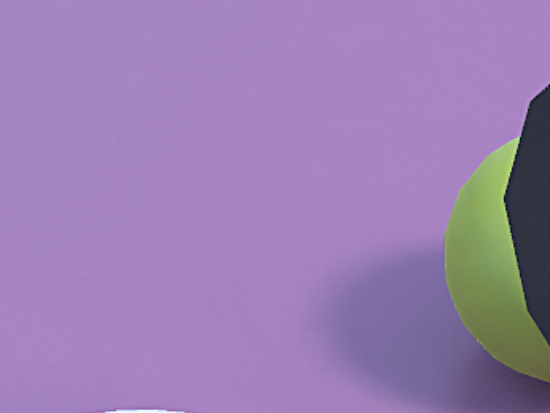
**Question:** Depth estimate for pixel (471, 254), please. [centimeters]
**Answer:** Maybe 68.3 cm.

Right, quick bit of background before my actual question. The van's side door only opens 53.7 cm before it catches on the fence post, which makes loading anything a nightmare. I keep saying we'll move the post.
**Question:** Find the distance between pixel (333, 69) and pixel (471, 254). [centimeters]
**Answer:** Estimated: 14.5 cm.

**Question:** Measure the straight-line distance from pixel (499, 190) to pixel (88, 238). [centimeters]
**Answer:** ~12.9 cm

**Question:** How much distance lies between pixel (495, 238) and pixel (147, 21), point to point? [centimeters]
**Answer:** Straight line: 19.4 cm.

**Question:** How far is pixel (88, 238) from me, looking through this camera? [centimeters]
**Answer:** Roughly 76 cm.

